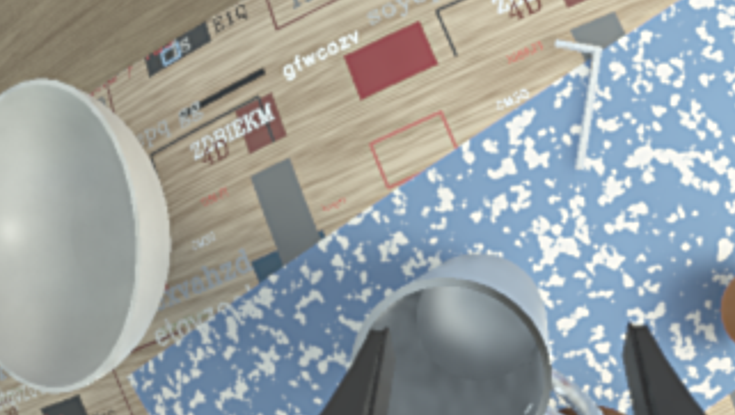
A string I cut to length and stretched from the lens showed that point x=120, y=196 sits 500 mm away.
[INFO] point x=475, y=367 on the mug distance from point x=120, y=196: 329 mm.
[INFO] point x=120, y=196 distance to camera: 500 mm.
